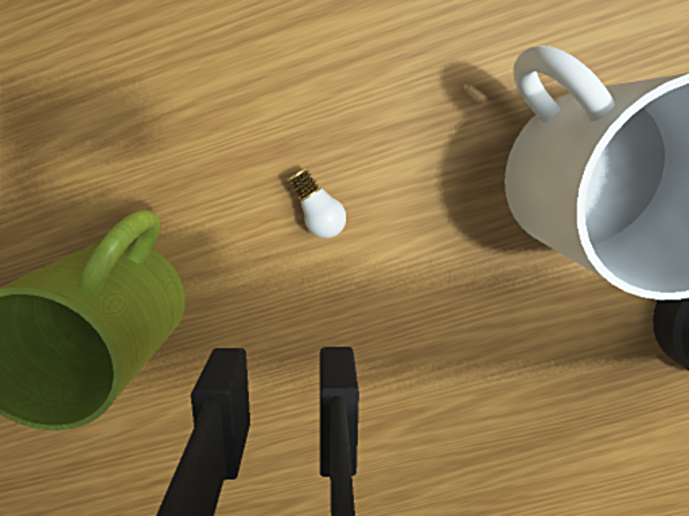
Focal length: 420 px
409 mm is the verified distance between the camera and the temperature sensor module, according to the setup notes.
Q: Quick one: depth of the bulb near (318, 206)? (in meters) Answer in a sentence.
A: It's about 0.224m away.
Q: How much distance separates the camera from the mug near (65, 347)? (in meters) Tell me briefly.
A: Looks like 0.241m.
